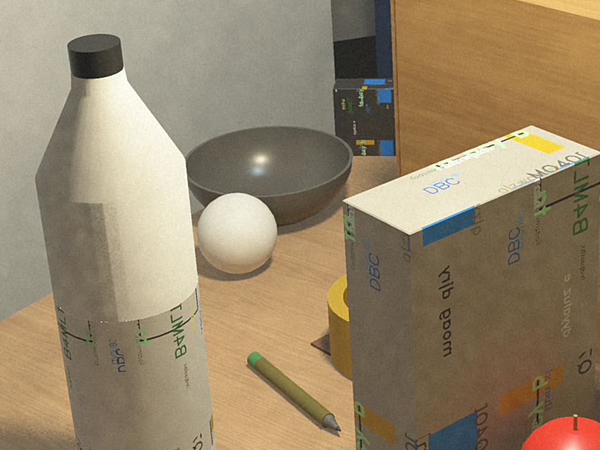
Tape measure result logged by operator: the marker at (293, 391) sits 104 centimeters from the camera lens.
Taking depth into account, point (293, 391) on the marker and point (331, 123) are 68 centimeters apart.
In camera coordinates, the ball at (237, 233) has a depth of 118 centimeters.
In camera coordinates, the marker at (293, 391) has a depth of 104 centimeters.
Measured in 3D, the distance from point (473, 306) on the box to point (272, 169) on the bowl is 52 centimeters.
